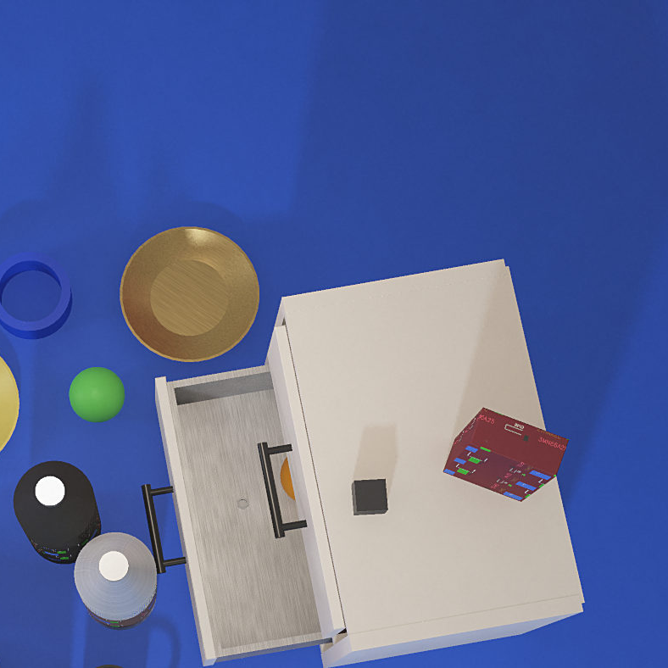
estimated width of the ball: 0.06 m
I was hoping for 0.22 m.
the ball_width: 0.06 m
